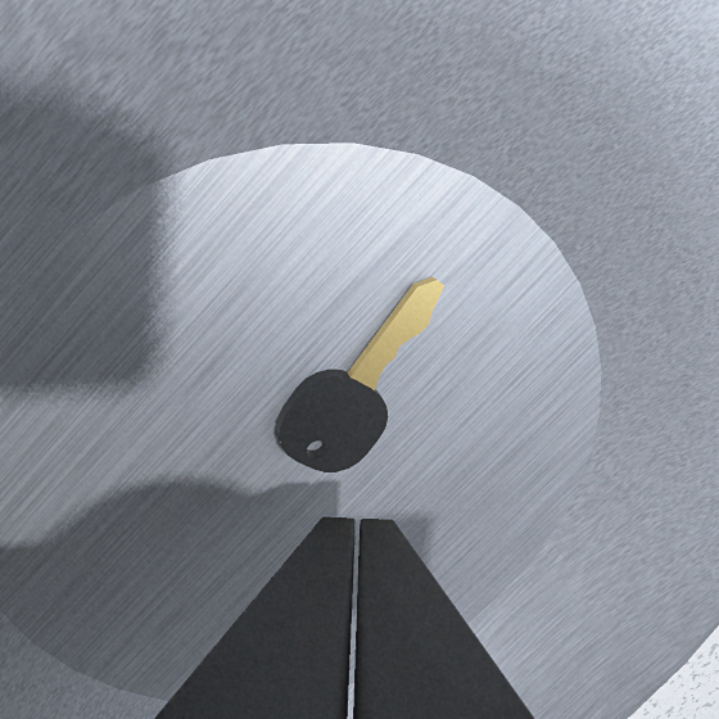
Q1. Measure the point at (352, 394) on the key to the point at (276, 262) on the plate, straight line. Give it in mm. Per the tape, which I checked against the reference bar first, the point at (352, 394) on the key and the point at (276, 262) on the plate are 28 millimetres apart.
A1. 28 millimetres.

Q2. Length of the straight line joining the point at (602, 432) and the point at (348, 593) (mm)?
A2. Approx. 80 millimetres.

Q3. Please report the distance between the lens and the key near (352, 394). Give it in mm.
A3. Approx. 111 millimetres.

